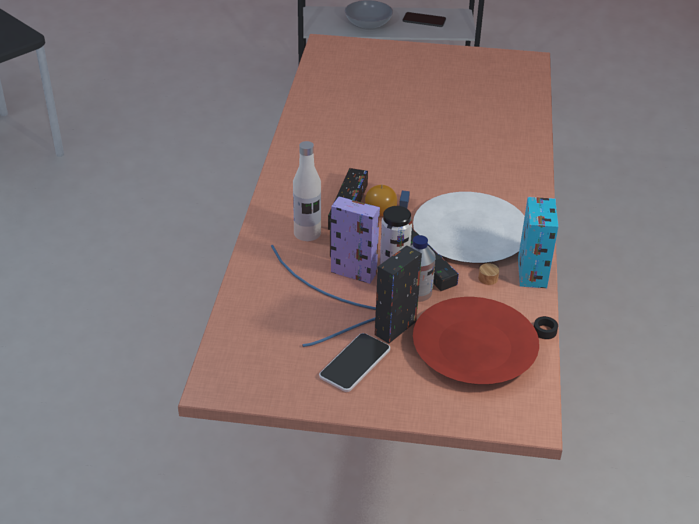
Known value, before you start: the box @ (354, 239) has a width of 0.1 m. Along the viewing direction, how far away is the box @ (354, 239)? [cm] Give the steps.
True span = 10.0 cm (as stated)
Opposite edges: (330, 239), (377, 241)
Span in pixels = sqrt((377 - 330)^2 + (241 - 239)^2) = 47 px
Focal length ≈ 1040 px
Distance = focal length * true span / span in pixels = 1040 * 10.0 / 47 = 221.3 cm
